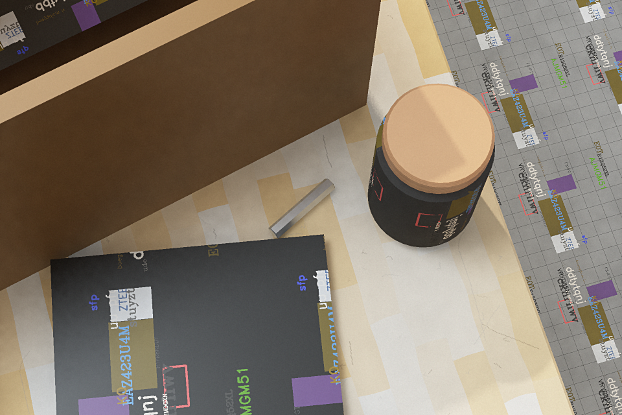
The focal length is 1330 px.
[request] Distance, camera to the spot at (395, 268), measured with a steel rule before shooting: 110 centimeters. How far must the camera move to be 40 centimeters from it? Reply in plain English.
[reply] It works out to 70 centimeters.
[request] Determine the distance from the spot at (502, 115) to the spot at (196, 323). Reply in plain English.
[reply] 132.5 centimeters
